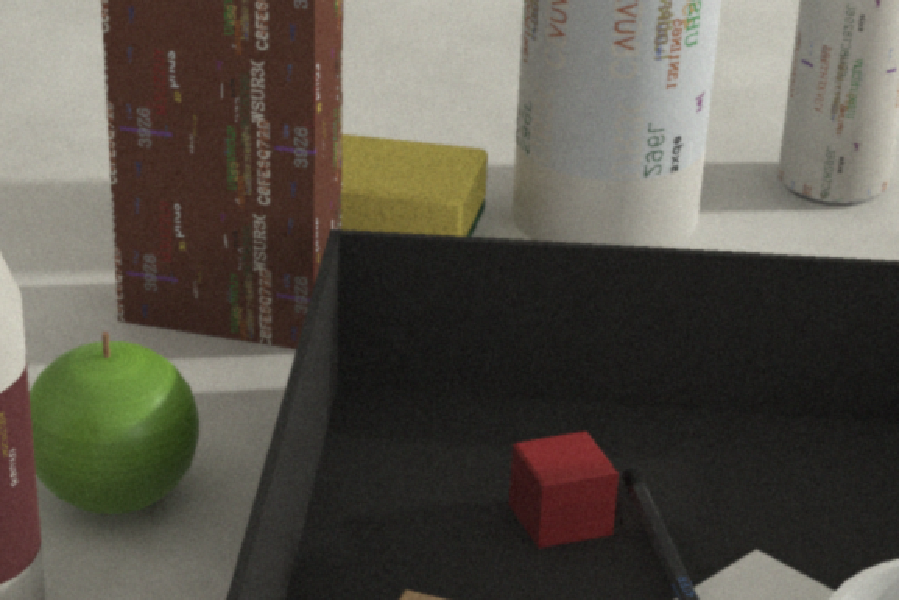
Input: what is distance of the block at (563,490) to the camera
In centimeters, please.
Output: 83.5
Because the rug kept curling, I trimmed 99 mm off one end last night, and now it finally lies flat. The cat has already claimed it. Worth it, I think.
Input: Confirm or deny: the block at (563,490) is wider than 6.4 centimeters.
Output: no
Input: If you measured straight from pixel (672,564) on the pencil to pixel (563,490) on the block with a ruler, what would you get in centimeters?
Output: 4.9
